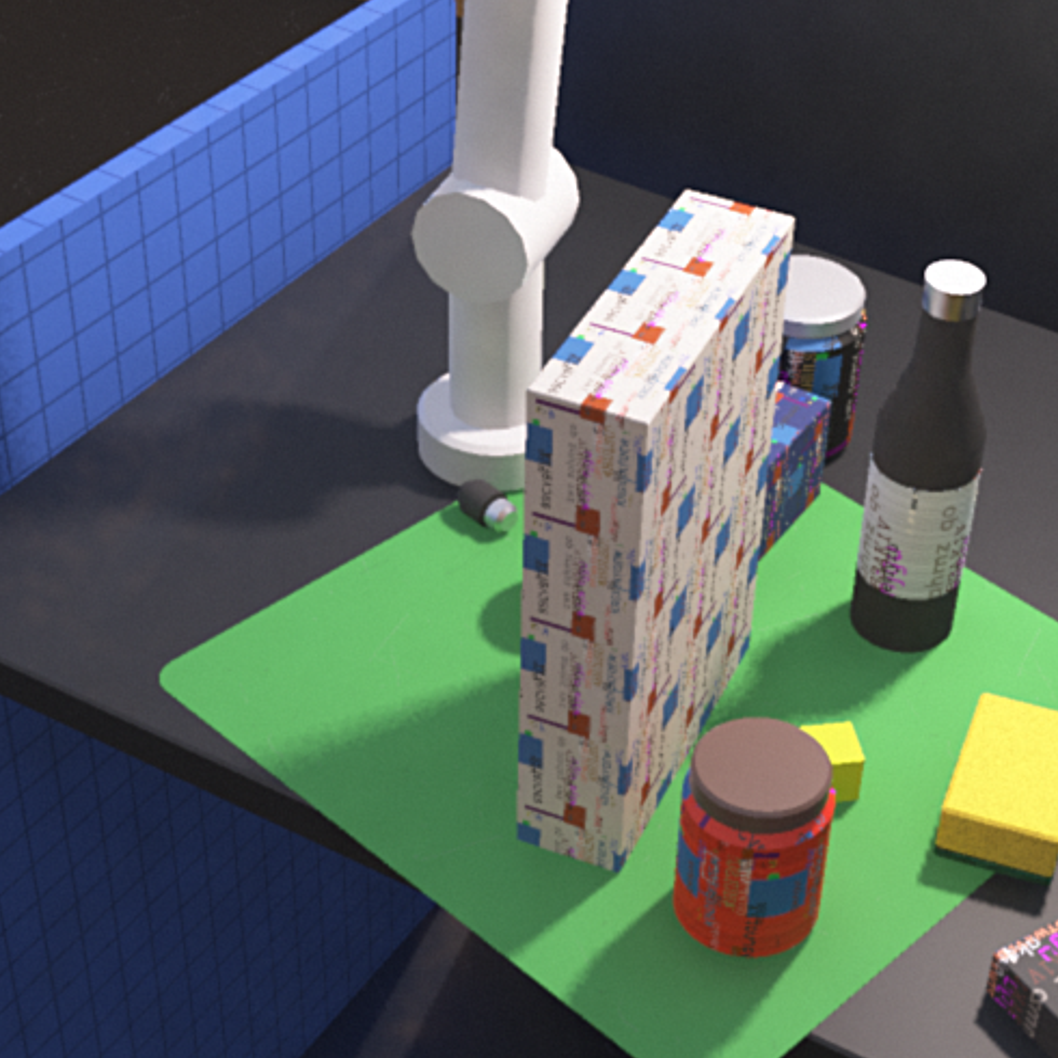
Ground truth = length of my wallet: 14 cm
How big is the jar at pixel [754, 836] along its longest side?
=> 11.6 cm
